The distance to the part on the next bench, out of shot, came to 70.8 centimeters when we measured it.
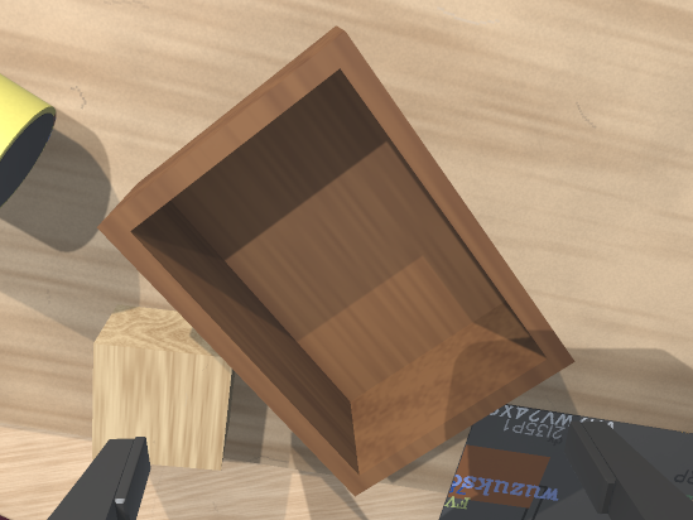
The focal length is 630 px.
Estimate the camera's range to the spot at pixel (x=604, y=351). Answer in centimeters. about 19.8 centimeters
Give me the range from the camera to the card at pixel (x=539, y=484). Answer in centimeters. about 21.6 centimeters
